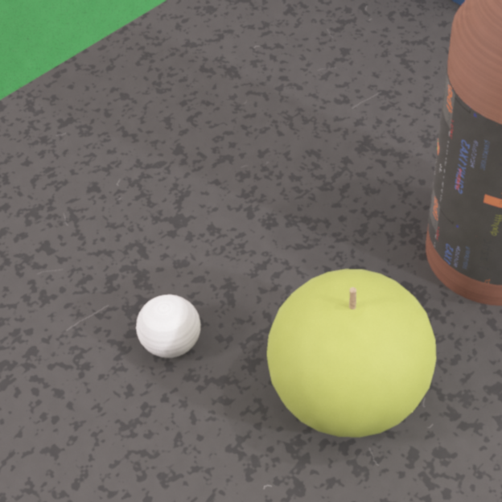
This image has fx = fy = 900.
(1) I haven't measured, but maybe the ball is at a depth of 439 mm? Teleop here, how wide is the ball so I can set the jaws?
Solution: 25 mm
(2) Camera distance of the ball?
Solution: 362 mm
